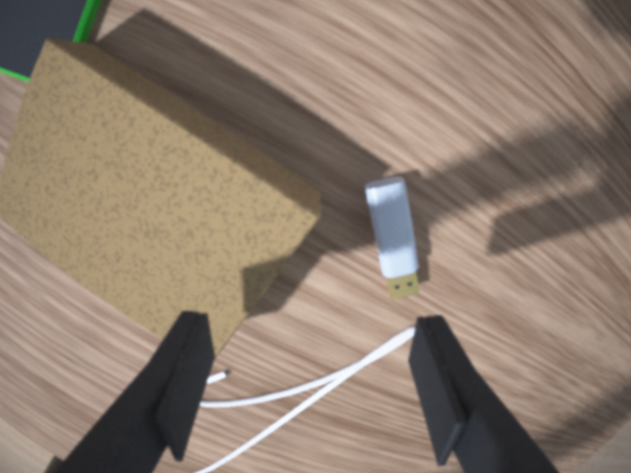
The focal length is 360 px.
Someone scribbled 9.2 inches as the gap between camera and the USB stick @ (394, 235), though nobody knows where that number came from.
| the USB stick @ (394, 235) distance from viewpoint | 5.2 inches |
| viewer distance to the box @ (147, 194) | 4.1 inches |
